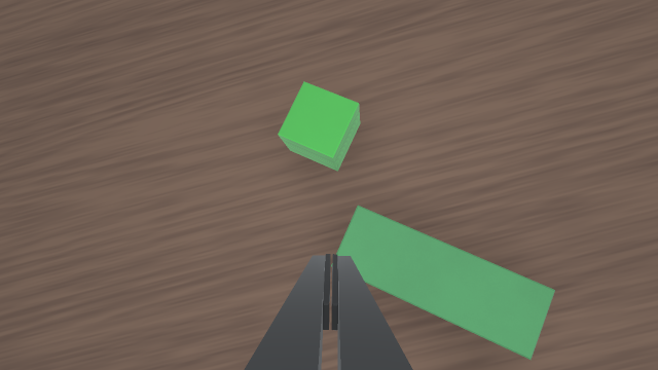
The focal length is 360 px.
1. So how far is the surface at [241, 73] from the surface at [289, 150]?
8.7 centimetres
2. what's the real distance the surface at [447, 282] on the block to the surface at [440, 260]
1.4 centimetres
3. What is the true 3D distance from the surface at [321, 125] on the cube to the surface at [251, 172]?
8.3 centimetres
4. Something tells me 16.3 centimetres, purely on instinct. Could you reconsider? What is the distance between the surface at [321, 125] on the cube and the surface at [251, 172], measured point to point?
8.3 centimetres
